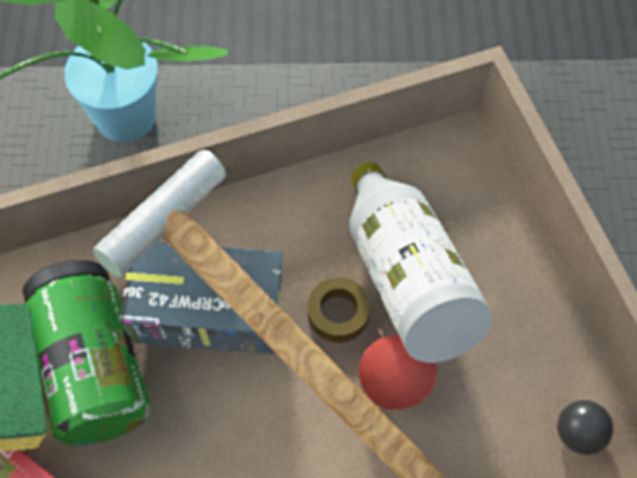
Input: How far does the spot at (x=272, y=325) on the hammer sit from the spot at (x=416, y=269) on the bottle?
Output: 0.118 metres
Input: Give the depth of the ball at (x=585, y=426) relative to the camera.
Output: 0.701 metres
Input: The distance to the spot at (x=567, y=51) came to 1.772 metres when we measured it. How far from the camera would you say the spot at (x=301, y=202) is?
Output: 0.819 metres
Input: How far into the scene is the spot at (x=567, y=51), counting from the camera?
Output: 1.772 metres
